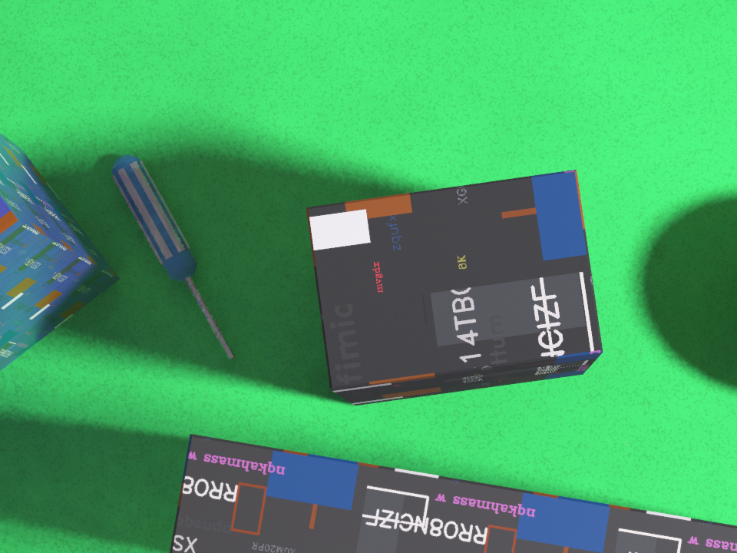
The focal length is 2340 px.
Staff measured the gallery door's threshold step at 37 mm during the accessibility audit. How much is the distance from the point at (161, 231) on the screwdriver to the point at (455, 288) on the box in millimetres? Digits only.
198

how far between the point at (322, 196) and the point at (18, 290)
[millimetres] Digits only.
166

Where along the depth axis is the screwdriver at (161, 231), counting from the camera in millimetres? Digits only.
968

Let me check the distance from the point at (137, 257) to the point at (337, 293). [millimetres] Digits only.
191

